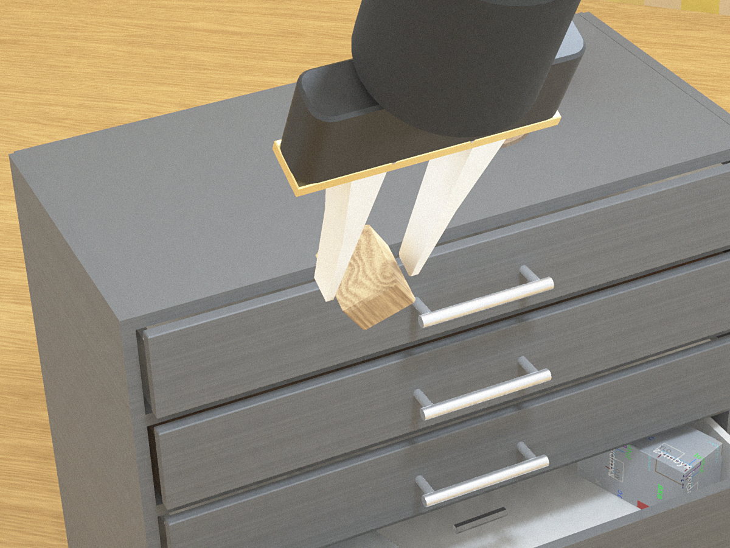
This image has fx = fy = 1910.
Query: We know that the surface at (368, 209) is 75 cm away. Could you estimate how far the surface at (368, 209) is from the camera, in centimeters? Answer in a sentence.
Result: I'll go with the given 75 cm.
